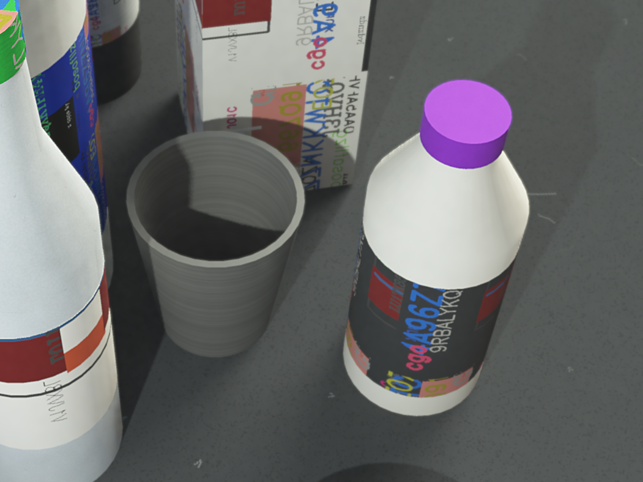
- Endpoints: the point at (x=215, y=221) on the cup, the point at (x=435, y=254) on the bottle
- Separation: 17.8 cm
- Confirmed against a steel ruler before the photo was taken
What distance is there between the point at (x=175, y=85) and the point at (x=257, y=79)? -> 15.3 cm
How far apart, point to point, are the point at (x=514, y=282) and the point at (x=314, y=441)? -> 16.7 cm
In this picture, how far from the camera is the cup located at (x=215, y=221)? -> 73.1 cm
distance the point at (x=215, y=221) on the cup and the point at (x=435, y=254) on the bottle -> 17.8 cm
